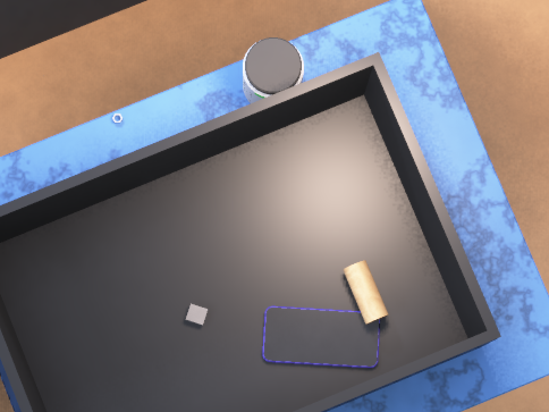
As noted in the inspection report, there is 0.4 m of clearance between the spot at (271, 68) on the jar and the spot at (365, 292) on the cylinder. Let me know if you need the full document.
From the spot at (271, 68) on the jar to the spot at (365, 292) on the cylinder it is 0.4 m.
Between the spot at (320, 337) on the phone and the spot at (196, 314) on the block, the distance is 0.2 m.
